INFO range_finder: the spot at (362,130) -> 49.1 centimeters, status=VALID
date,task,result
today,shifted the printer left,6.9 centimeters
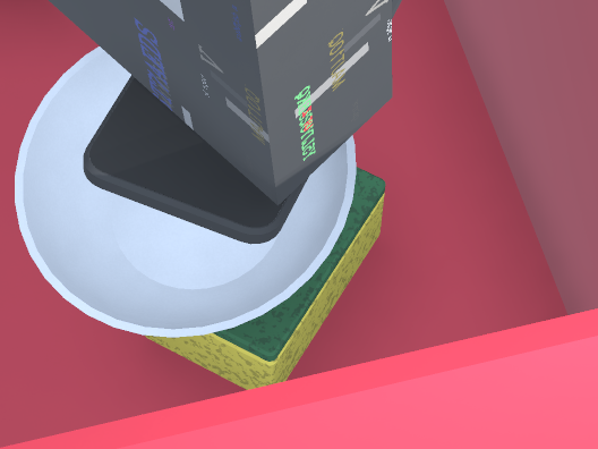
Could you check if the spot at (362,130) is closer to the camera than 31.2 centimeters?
No.
